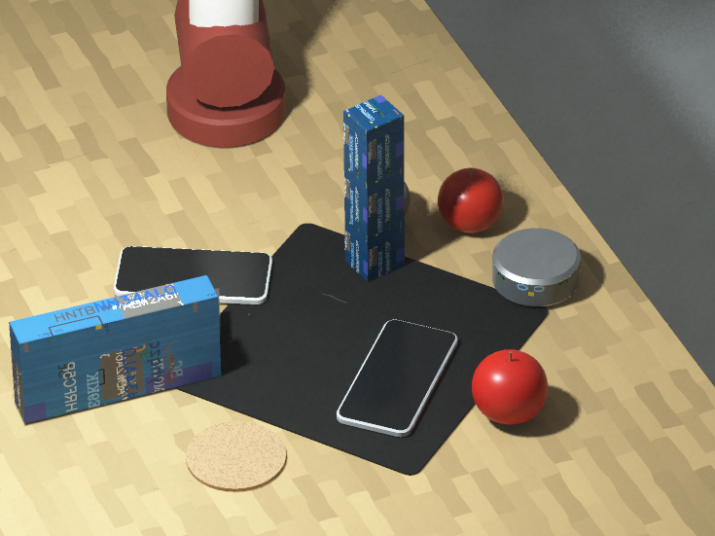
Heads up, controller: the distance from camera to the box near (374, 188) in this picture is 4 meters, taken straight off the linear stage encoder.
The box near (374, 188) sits 4 meters from the camera.
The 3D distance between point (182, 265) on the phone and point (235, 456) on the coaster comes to 0.25 meters.
